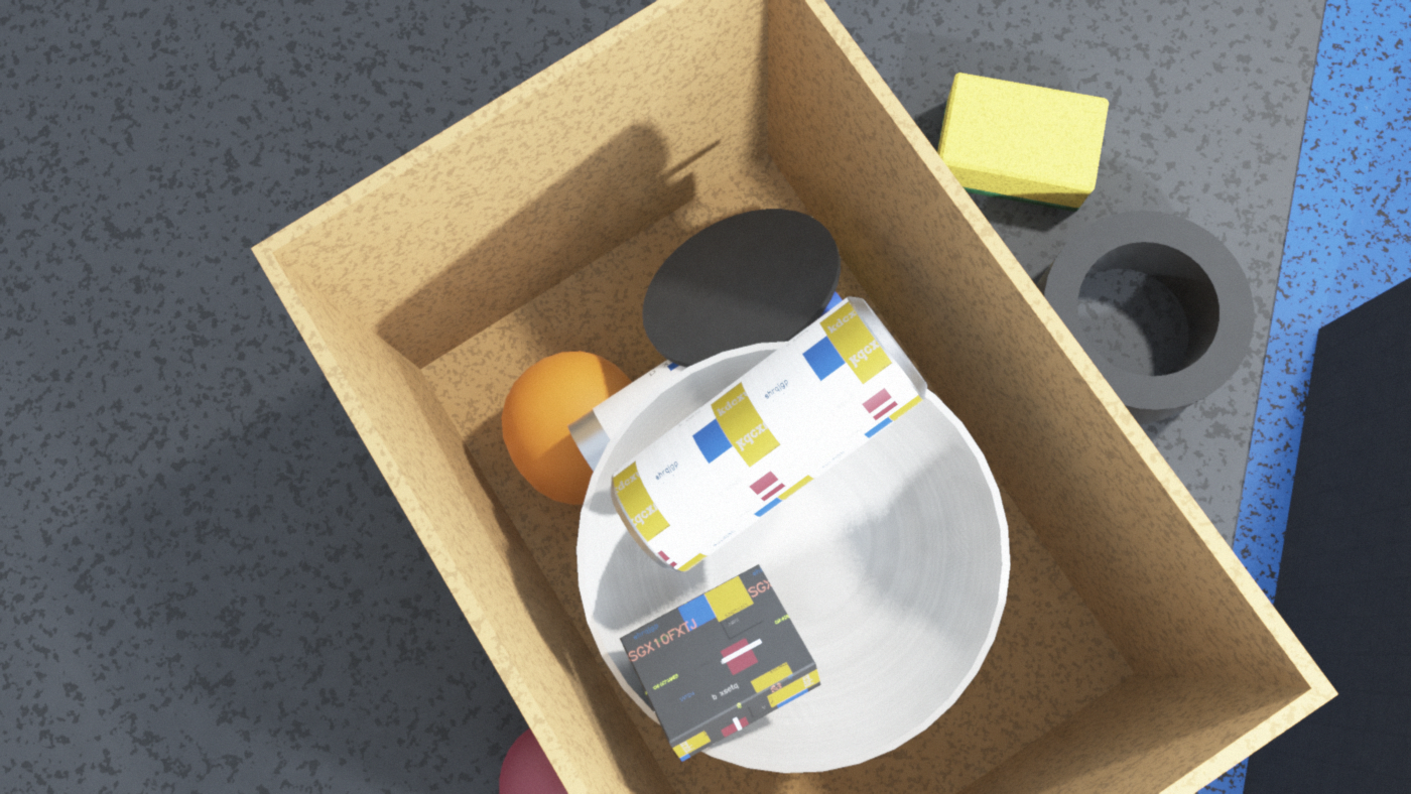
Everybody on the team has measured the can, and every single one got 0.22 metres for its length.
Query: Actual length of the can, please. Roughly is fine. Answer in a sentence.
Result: You said it's 0.22 metres.
